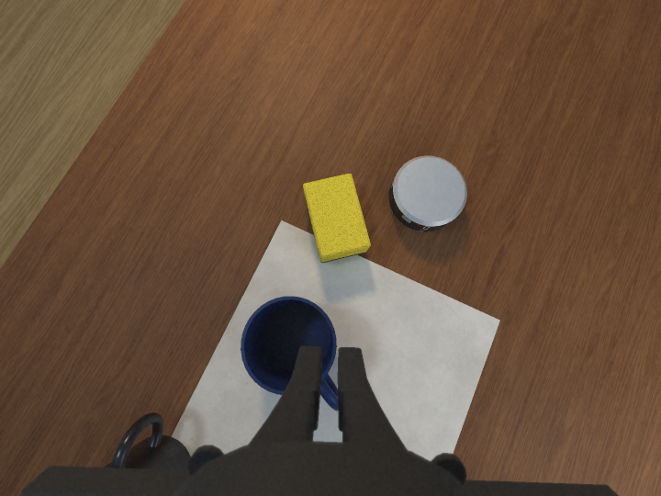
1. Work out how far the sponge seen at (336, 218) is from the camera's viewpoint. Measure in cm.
36.7
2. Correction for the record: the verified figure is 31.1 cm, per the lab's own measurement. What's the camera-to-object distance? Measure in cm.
31.1
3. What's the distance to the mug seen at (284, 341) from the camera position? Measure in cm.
31.9
